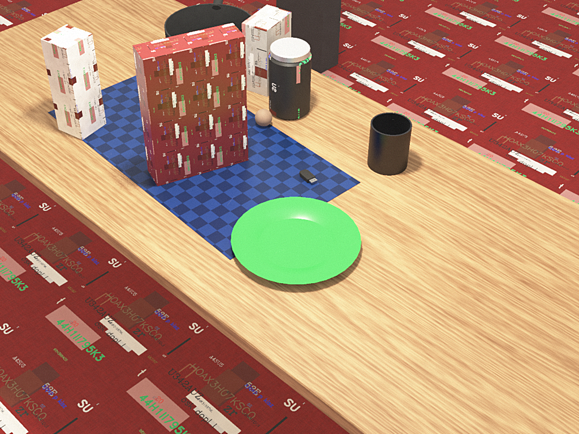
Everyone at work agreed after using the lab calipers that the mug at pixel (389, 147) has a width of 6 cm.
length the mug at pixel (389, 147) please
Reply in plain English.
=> Along its longest axis, the mug at pixel (389, 147) measures 10 cm.
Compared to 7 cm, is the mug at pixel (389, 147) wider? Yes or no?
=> no
